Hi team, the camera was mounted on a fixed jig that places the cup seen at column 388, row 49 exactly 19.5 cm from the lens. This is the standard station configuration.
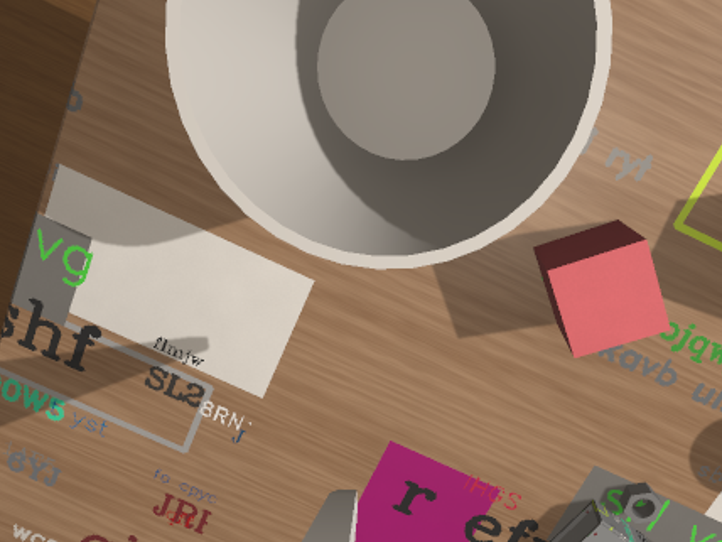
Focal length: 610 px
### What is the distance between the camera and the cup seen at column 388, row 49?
From what you told me, 19.5 cm.

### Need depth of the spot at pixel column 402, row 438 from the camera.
23.8 cm.

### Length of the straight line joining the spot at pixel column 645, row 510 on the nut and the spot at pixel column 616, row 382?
5.5 cm

